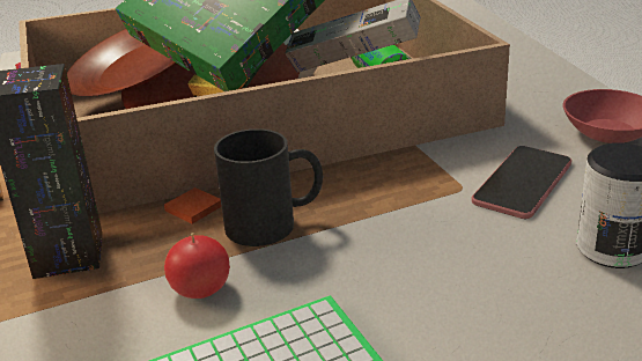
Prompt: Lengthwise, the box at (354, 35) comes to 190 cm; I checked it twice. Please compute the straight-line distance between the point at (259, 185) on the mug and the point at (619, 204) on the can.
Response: 361 mm

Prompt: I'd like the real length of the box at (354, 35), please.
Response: That 190 cm doesn't fit this picture. I'd estimate 189 mm.

